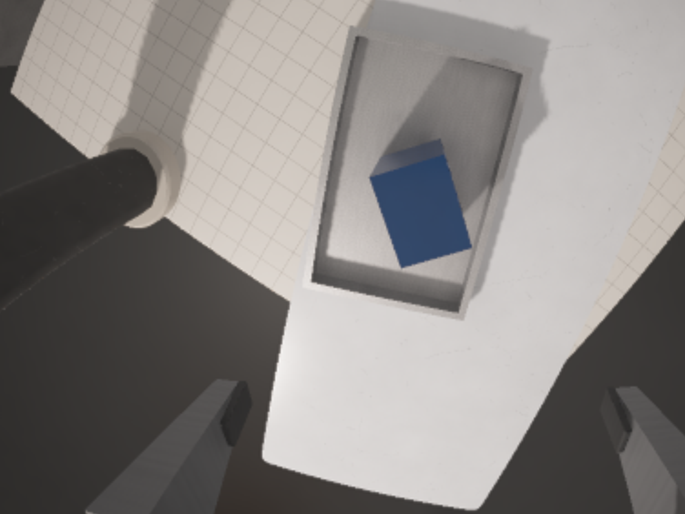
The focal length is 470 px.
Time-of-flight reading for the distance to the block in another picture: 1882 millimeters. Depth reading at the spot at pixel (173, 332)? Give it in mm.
1408
